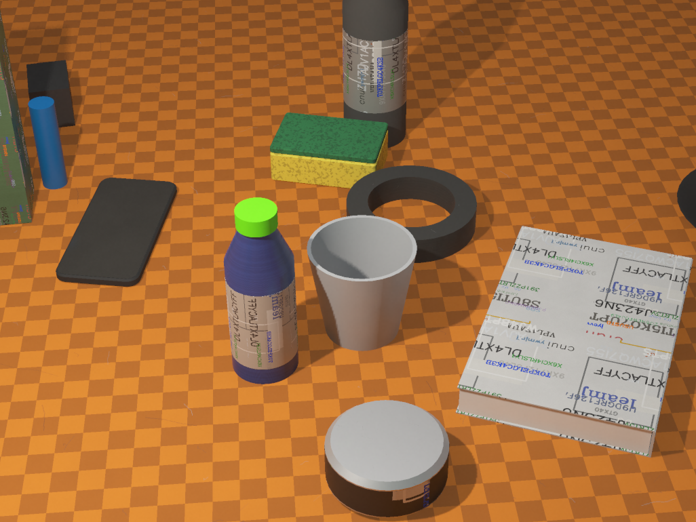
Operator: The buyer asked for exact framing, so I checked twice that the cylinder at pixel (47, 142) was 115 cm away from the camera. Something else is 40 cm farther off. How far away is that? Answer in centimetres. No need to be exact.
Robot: 155 cm
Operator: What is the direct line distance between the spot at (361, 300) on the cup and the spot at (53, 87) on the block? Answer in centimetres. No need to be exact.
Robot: roughly 45 cm
